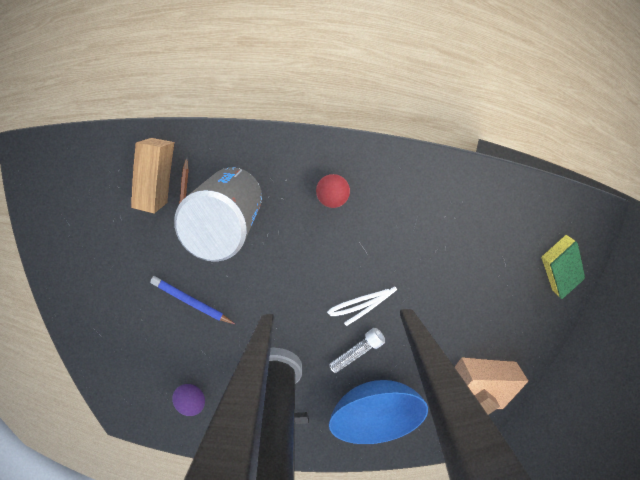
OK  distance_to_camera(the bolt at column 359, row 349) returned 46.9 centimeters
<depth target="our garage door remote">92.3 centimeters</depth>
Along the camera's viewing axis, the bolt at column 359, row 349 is 46.9 centimeters out.
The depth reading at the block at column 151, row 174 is 32.4 centimeters.
